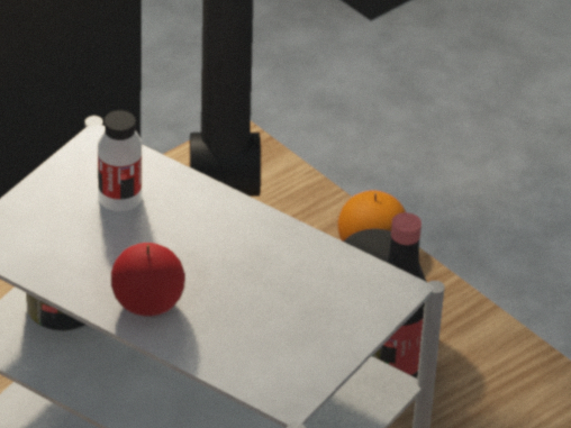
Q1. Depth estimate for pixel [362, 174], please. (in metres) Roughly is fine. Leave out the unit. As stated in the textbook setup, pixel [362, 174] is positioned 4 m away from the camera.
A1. 4

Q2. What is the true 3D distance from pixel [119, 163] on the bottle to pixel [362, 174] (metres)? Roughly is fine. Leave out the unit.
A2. 1.4

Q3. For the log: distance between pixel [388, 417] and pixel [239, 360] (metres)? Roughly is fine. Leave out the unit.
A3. 0.2

